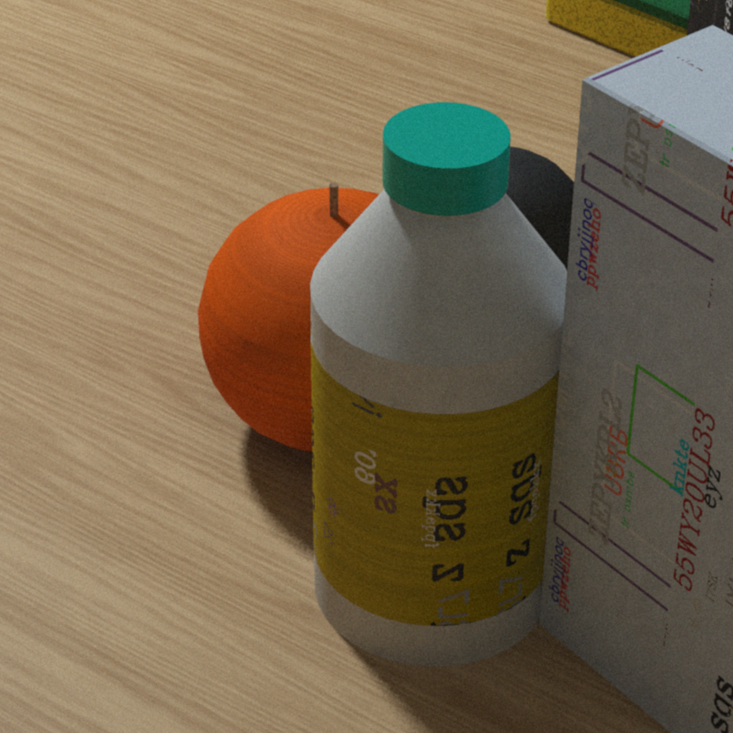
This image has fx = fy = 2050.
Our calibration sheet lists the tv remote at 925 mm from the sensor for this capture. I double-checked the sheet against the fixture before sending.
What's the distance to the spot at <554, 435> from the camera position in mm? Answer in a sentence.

Seen from the camera, the spot at <554, 435> lies at a depth of 517 mm.

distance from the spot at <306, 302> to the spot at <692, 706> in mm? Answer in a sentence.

In the real scene, the spot at <306, 302> and the spot at <692, 706> are separated by 151 mm, point to point.

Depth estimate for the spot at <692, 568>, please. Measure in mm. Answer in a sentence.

The range from the camera to the spot at <692, 568> is 489 mm.

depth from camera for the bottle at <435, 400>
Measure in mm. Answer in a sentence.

Seen from the camera, the bottle at <435, 400> lies at a depth of 488 mm.

